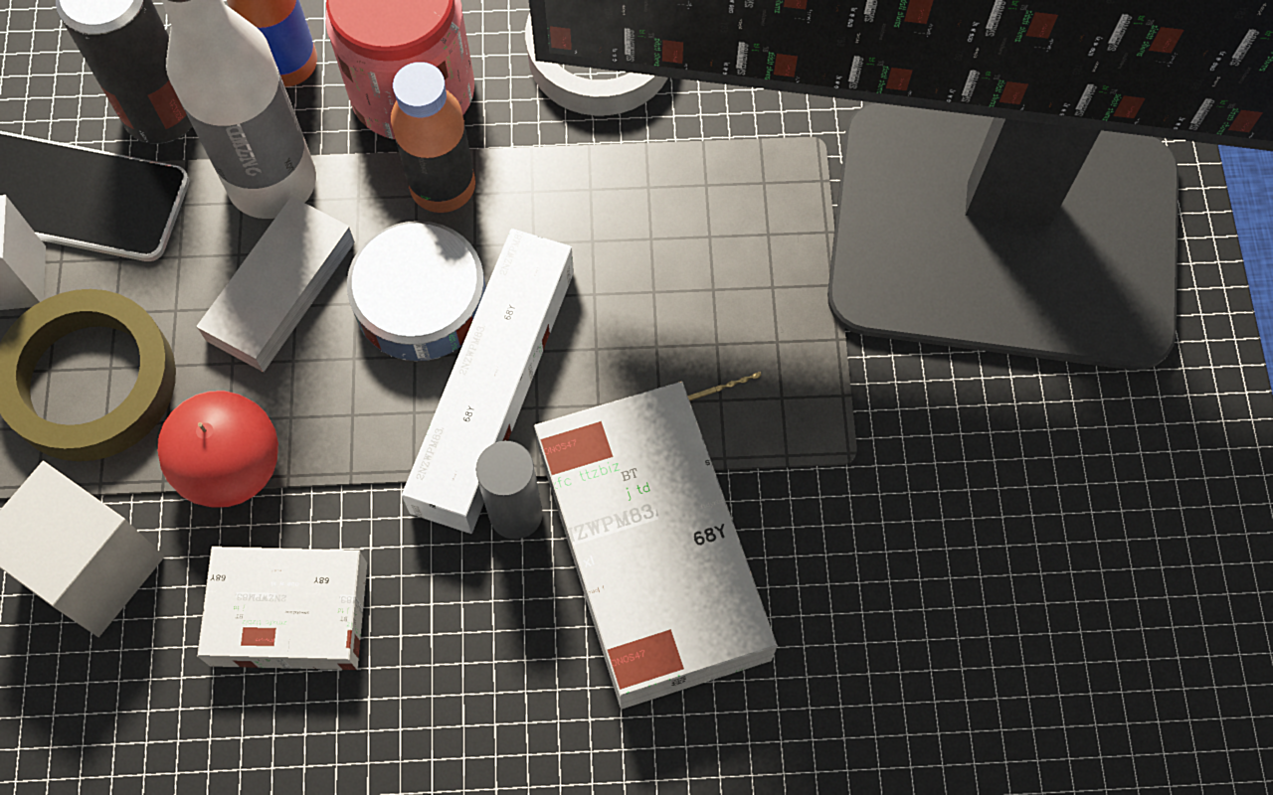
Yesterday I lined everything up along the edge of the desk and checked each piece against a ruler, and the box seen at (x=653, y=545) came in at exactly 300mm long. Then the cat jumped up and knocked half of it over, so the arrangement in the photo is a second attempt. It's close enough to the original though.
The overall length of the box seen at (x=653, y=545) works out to 300mm.
